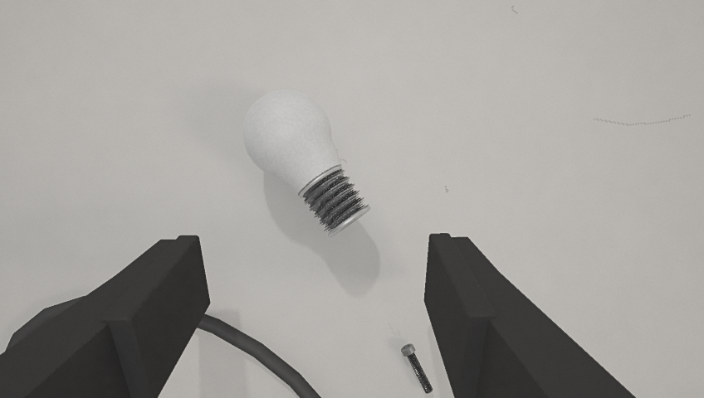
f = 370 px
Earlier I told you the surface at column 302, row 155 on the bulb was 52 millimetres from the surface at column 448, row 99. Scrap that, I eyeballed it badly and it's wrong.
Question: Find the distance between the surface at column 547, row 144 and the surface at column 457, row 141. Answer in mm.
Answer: Approx. 32 millimetres.

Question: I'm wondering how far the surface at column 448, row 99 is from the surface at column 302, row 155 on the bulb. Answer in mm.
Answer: Approx. 61 millimetres.

